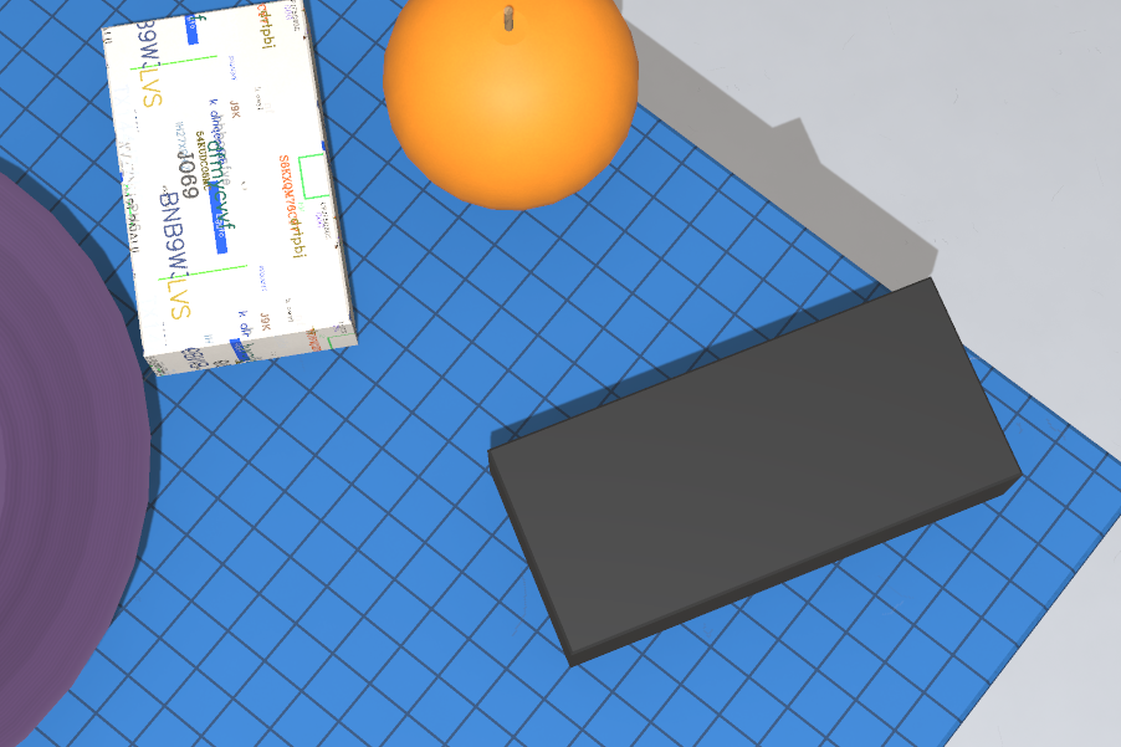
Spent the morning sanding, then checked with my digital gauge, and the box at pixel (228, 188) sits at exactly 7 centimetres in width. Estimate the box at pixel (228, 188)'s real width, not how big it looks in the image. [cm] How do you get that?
True span: about 7.0 cm (as stated)
Answer: 7.0 cm
